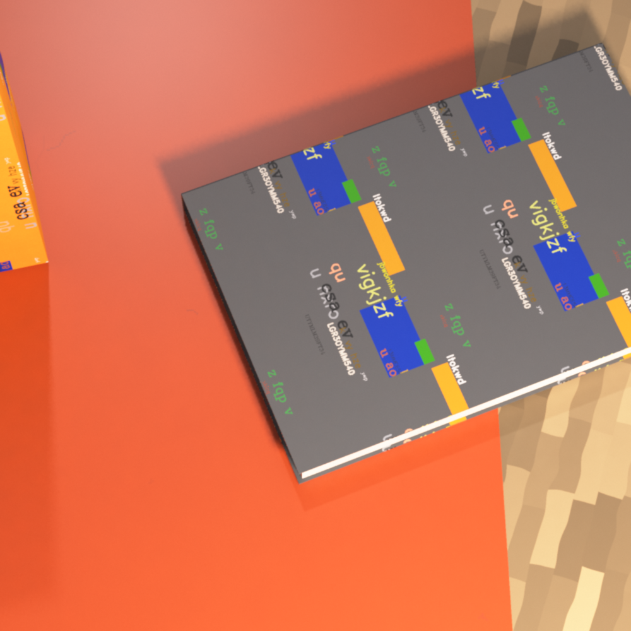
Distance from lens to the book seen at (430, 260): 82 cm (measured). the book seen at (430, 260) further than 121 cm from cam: No.
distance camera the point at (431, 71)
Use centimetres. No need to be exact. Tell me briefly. The depth at the point at (431, 71) is 87 cm.
